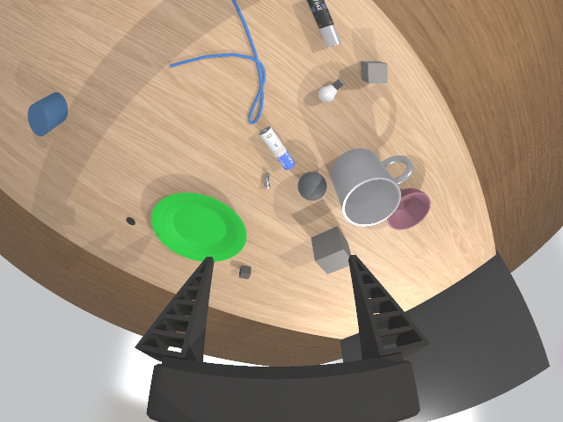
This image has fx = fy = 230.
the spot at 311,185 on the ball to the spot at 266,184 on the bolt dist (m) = 0.072
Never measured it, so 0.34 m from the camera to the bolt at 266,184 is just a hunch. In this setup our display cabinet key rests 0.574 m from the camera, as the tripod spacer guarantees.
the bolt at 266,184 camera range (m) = 0.349
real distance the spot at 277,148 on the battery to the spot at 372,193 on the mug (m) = 0.17
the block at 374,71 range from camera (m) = 0.221
